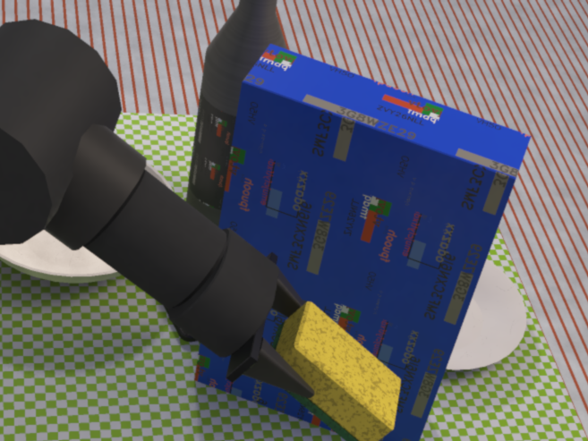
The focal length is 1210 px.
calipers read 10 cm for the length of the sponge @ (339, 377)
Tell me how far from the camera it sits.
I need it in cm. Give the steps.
True size = 10.0 cm (your figure)
Edge pixels: (277, 328), (393, 428)
Size in the image = √((393 − 277)² + (428 − 328)²) = 153 px
Distance = focal length × true size / size in the image = 1210 × 10.0 / 153 = 79.1 cm
